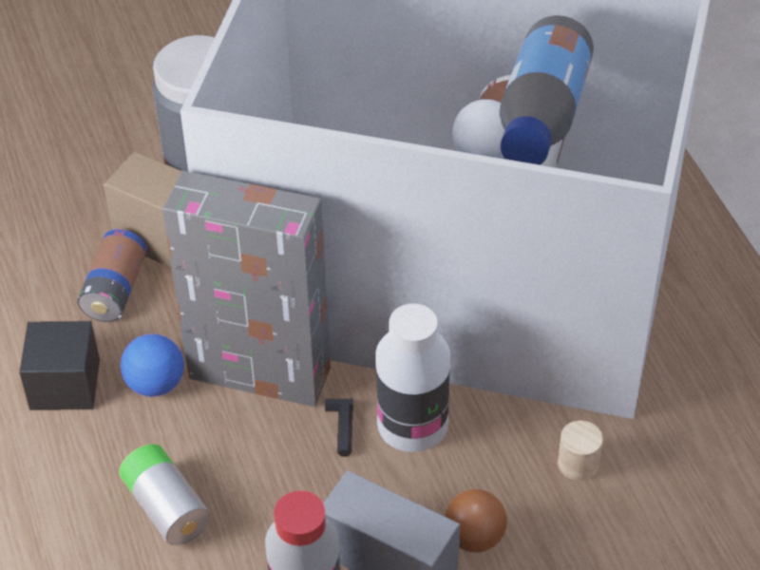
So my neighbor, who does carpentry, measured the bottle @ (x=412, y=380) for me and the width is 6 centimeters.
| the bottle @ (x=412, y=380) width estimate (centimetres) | 6 |
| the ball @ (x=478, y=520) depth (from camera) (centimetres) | 139.2 |
